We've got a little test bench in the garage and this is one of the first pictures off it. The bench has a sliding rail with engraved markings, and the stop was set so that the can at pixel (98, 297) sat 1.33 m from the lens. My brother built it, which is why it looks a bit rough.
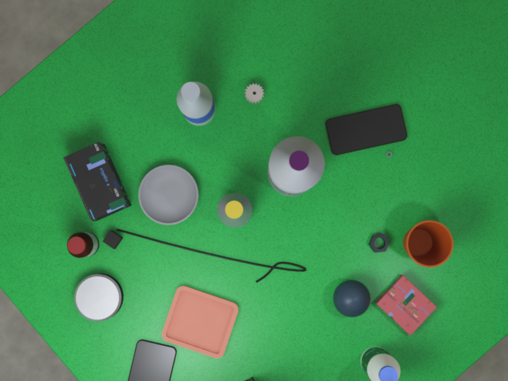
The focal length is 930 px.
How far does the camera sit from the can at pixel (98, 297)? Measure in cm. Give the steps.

Distance from the camera = 133.0 cm, as given
Answer: 133.0 cm
